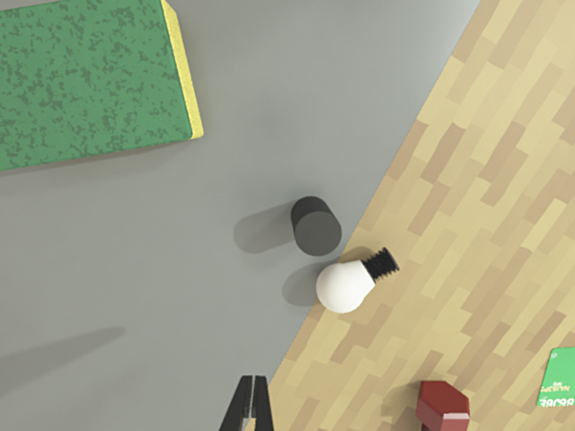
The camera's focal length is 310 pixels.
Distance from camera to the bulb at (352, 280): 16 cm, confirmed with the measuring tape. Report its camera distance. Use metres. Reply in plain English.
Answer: It's 0.16m away.
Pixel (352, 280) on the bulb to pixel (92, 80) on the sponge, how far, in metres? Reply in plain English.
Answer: I get 0.146m.
